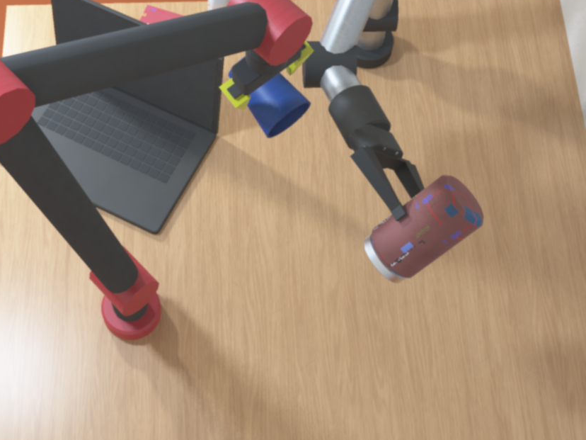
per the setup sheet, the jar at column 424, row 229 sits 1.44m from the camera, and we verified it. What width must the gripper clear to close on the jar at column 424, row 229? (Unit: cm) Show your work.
Depth ≈ 144.0 cm (from the question)
Opposite edges: (404, 204), (441, 255)
Size in pixels = sqrt((441 - 404)^2 + (255 - 204)^2) = 63 px
Focal length ≈ 1070 px
Physical size = depth * size in pixels / focal length = 144.0 * 63 / 1070 = 8.5 cm
